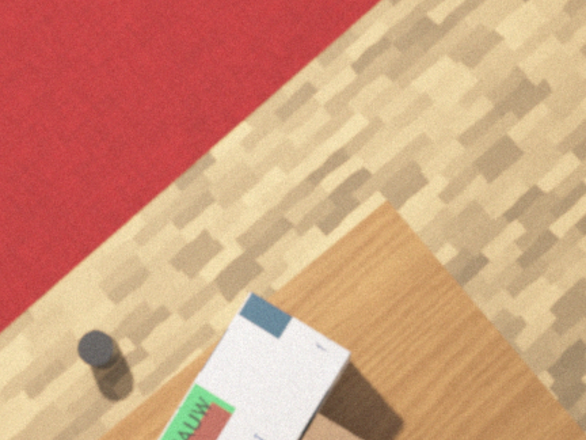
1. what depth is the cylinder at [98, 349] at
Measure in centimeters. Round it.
That's 118 centimeters.
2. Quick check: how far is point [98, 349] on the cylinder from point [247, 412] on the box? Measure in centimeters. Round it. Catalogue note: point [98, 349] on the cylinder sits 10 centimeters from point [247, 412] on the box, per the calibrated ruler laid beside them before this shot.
No need to estimate: it's 10 centimeters.
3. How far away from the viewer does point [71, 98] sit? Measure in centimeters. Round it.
That's 187 centimeters.
